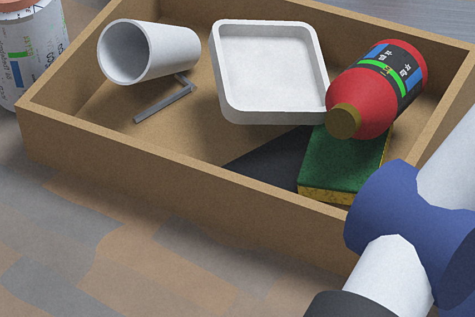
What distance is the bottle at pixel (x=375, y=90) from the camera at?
1082 mm

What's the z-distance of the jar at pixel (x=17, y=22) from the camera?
1186 mm

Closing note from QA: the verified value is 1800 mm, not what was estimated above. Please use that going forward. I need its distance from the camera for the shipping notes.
1800 mm

